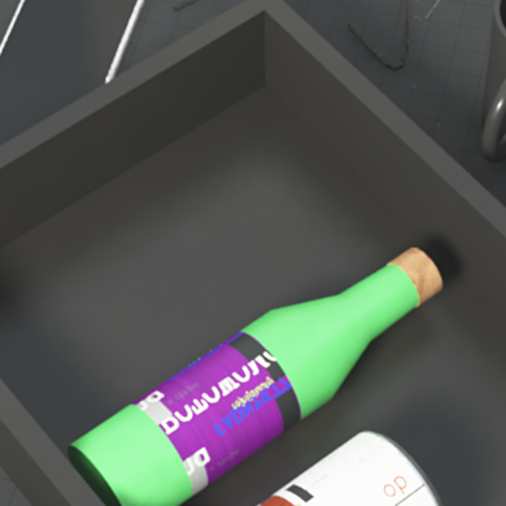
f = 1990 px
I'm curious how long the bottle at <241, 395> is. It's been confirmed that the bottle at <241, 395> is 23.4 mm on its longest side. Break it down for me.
23.4 mm can't be right, so I'll go by the picture.
Distance from the camera: about 109.5 cm
Opposite edges: (97, 494), (431, 262)
Size in the image = sqrt((431 - 97)^2 + (494 - 262)^2) = 407 px
Actual size = distance from the camera * size in the image / focal length = 109.5 * 407 / 1990 = 22.4 cm
